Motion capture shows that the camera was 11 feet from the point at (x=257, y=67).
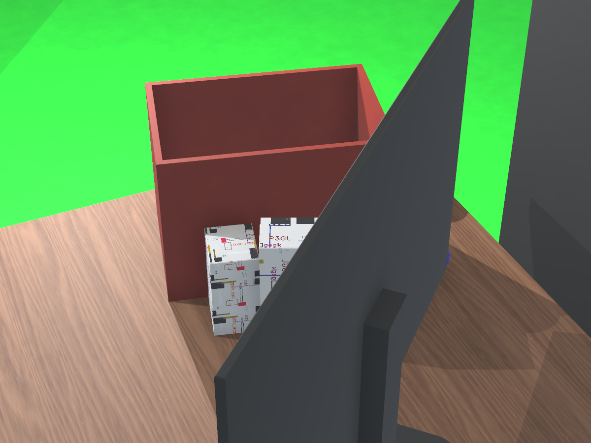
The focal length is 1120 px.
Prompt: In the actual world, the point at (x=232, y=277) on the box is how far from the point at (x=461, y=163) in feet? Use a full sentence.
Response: A straight line from the point at (x=232, y=277) on the box to the point at (x=461, y=163) would be 5.3 feet long.

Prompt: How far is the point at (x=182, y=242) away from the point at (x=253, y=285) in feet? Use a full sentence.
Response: From the point at (x=182, y=242) to the point at (x=253, y=285) it is 0.4 feet.

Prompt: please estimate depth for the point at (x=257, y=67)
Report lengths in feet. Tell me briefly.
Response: The scene depth at the point at (x=257, y=67) is 11 feet.

